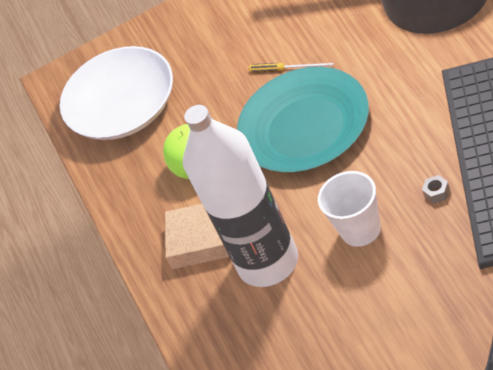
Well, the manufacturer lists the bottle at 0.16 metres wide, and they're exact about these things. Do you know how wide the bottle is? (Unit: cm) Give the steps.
Physical span ≈ 16.0 cm (as stated)
There's nothing to calculate: the width is 16.0 cm.
